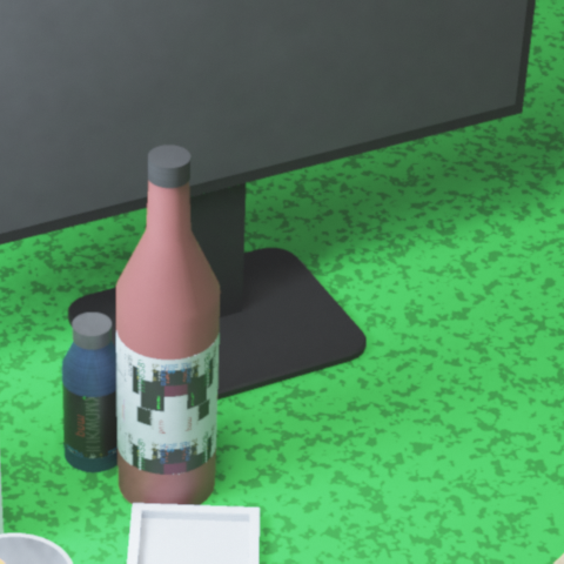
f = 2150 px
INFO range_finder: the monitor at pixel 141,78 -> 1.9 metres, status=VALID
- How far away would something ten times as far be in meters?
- 19 metres.
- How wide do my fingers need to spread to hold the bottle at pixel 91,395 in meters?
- 0.05 metres.
